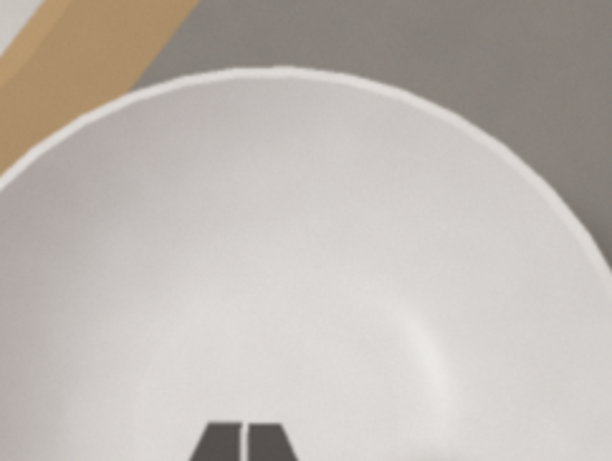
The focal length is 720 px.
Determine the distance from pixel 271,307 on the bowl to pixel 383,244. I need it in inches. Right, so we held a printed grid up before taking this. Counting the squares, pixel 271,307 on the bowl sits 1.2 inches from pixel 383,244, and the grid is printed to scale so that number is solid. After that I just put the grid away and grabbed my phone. 1.2
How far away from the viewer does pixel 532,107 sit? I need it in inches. 7.9
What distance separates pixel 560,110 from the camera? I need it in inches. 7.9
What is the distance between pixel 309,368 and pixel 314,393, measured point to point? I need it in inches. 0.2
